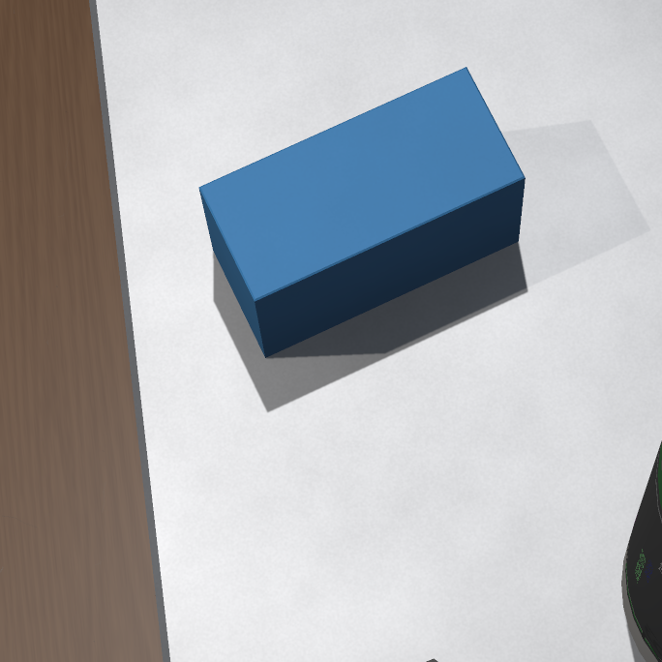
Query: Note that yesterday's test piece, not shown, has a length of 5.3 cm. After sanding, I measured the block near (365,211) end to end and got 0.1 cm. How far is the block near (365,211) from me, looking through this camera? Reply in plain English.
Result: Close to 64.4 cm.
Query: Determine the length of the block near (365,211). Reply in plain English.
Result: That 0.1 cm doesn't fit this picture. I'd estimate 7.7 cm.
